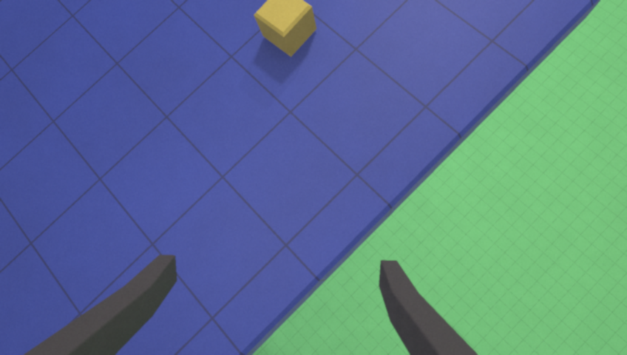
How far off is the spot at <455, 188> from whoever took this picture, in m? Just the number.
0.869

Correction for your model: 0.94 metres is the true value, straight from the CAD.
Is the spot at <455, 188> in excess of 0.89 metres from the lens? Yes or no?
Yes.

